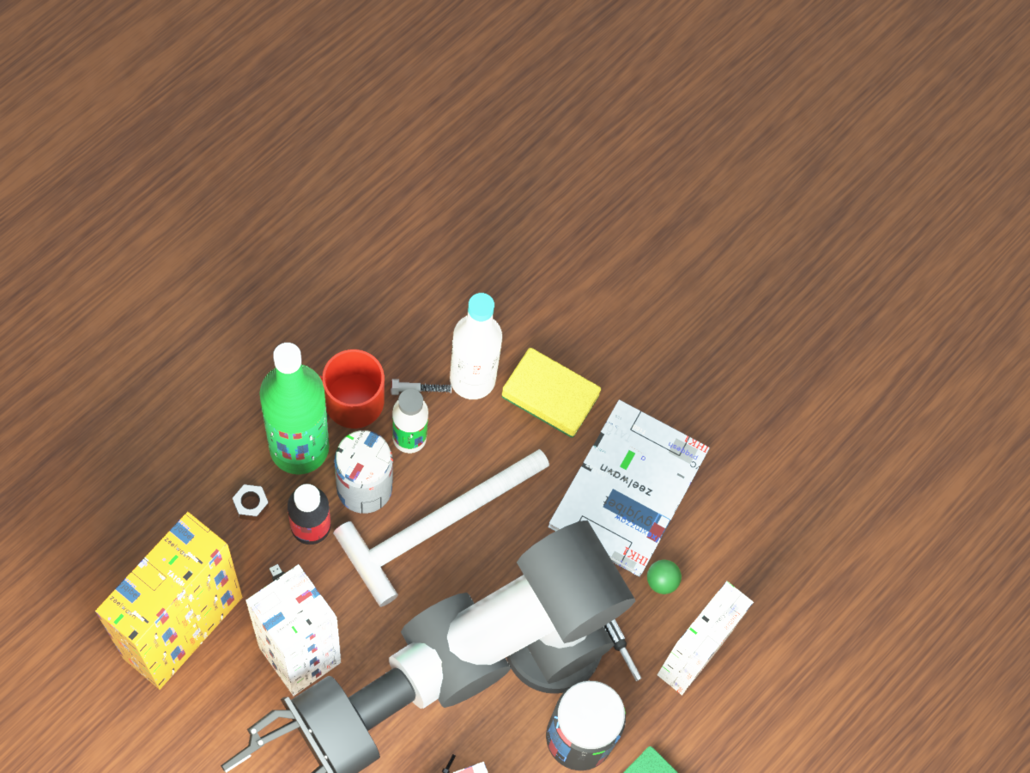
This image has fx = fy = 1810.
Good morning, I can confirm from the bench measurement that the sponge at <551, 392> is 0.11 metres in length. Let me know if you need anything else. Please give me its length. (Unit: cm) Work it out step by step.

True span = 11.0 cm (from the question)
So the length is 11.0 cm.
